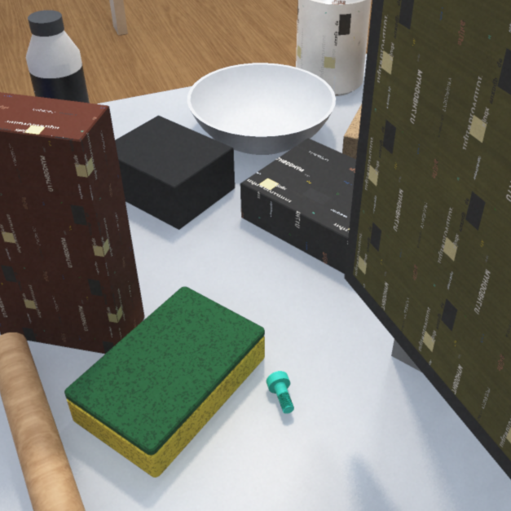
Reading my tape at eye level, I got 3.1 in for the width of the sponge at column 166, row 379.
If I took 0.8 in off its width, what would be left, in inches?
2.3 in
